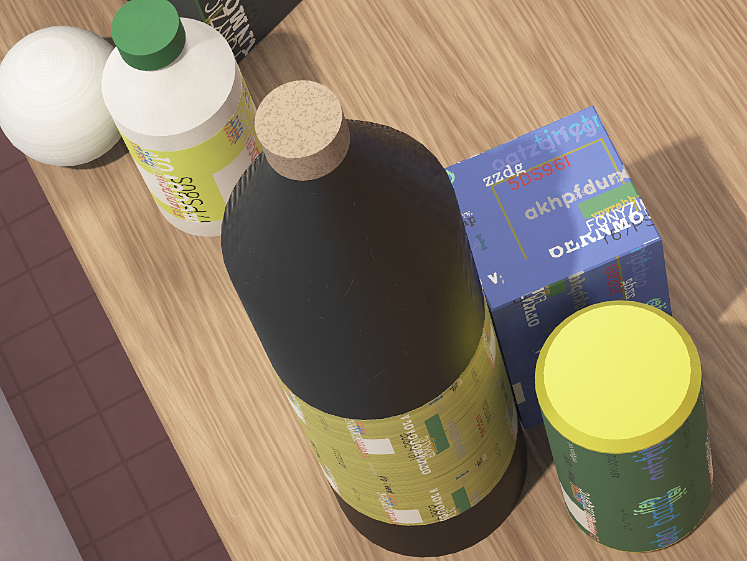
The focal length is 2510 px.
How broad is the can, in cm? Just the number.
6.4

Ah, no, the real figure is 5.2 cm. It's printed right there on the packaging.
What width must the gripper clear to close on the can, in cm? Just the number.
5.2

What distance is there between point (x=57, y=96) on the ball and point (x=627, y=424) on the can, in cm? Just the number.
27.3

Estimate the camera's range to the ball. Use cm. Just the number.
94

